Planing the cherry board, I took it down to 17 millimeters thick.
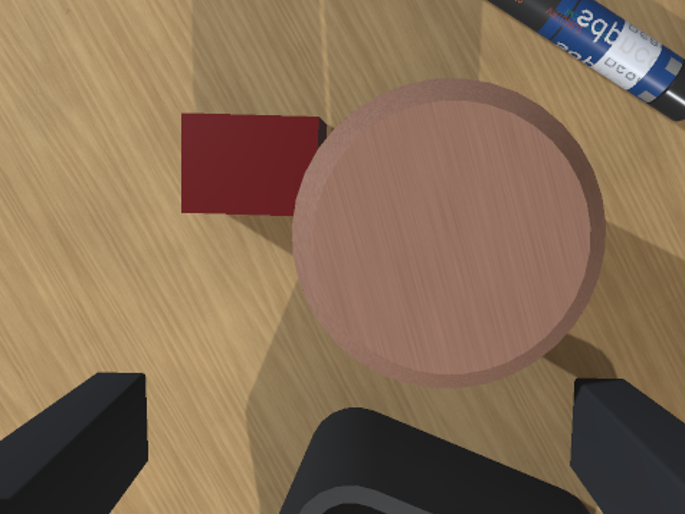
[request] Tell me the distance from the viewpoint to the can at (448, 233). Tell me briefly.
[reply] It's 96 millimeters away.
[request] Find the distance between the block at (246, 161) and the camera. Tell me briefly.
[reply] The depth is 193 millimeters.
